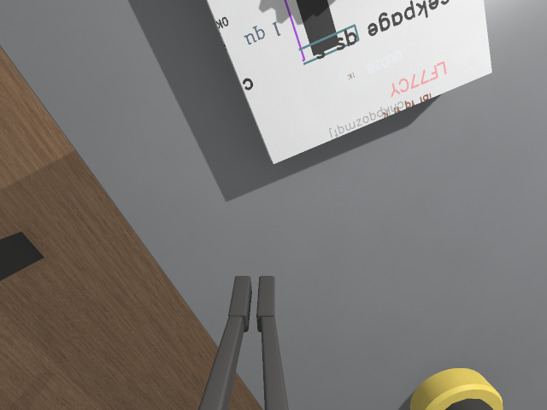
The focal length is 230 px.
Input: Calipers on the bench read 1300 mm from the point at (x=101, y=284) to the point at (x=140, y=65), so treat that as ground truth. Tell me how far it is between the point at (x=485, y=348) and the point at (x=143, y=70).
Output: around 395 mm
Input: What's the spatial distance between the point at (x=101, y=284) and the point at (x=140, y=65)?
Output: 1300 mm
